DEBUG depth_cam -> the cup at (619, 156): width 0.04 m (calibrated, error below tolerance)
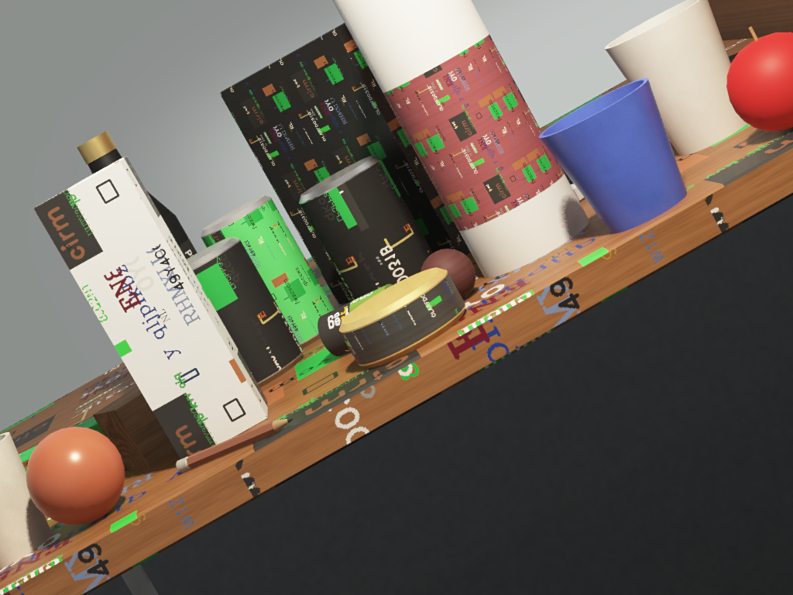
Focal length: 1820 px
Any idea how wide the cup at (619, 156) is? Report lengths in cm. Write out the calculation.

Actual size: about 4.0 cm (given)
No estimate is needed, so the answer is 4.0 cm.
